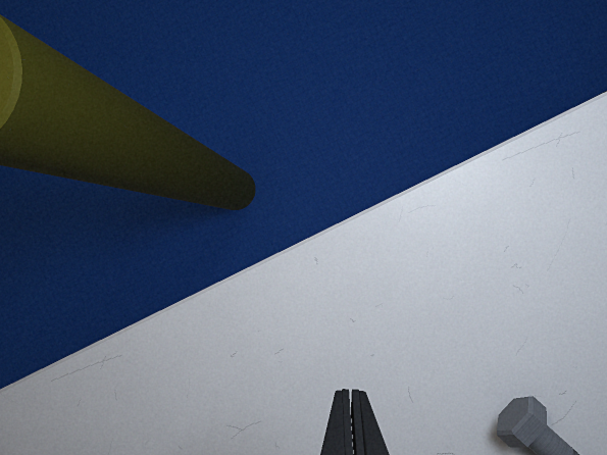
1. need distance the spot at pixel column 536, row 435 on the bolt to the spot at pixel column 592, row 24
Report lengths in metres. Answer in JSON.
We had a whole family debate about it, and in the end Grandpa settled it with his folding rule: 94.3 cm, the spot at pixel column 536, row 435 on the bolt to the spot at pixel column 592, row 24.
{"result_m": 0.943}
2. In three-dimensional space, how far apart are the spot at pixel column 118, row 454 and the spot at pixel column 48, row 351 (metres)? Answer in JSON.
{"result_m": 0.843}
